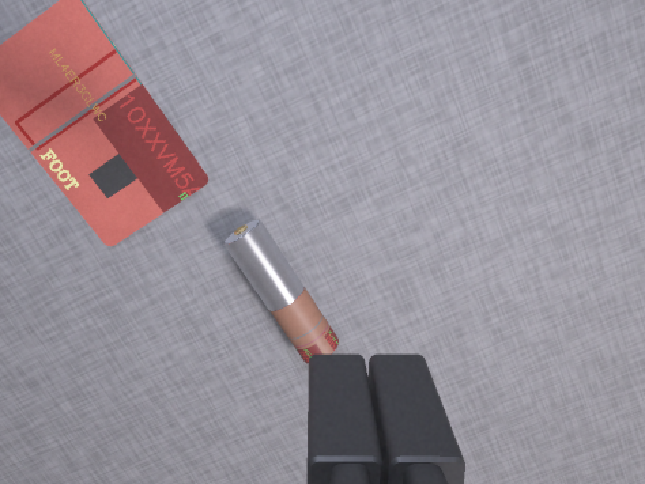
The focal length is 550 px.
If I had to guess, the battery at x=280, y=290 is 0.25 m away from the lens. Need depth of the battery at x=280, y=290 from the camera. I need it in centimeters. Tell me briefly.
It's 22.4 cm away.
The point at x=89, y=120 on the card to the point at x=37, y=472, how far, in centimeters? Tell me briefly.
roughly 17.7 cm
